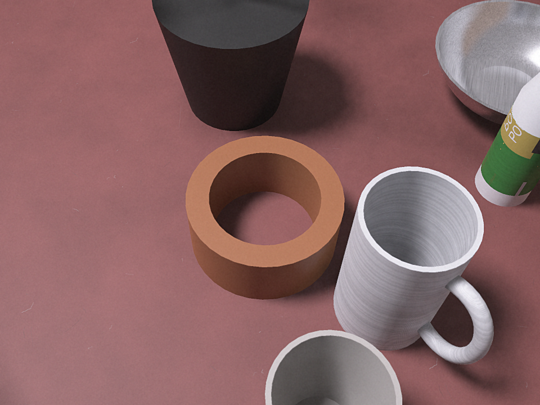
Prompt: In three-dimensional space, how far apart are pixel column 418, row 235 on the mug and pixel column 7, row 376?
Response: Approx. 10.9 inches.

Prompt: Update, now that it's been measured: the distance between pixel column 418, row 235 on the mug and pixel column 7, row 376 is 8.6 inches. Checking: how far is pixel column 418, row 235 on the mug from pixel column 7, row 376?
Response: 8.6 inches.

